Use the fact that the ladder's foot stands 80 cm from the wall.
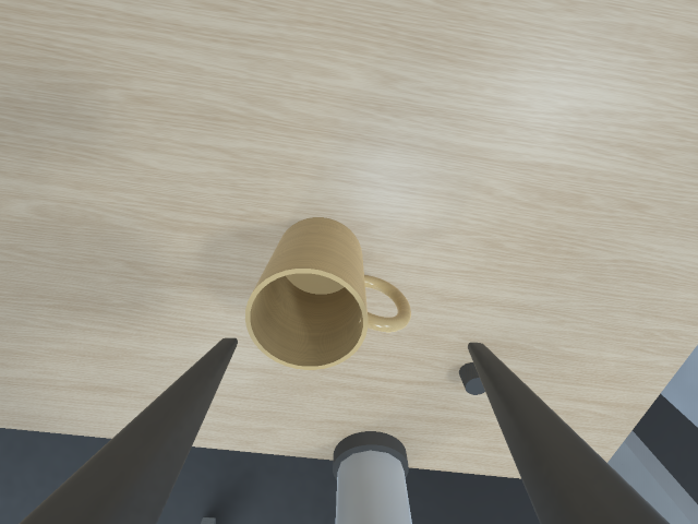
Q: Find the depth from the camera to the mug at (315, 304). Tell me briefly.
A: About 28 cm from the camera.
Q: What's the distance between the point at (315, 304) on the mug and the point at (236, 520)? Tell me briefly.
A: Approximately 226.2 cm.
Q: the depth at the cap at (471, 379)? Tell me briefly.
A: Roughly 31.6 cm from the viewpoint.
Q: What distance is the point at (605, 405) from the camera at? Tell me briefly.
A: 36 cm or so.
